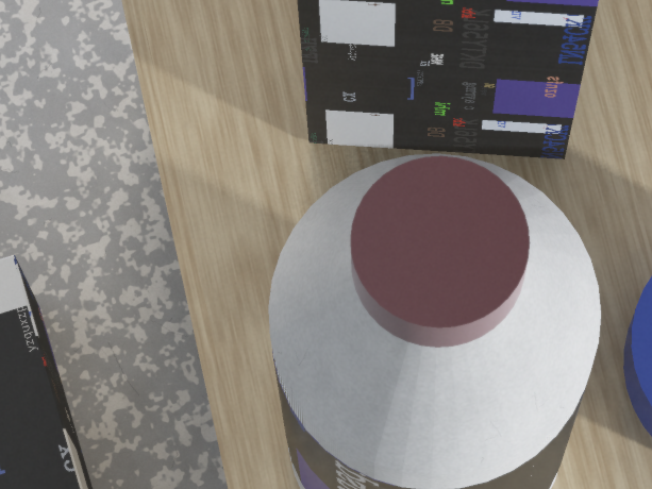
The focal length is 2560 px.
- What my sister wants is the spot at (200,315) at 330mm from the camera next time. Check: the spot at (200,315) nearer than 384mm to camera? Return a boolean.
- False
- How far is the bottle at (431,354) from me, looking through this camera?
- Measured from the camera, the bottle at (431,354) is 440mm away.
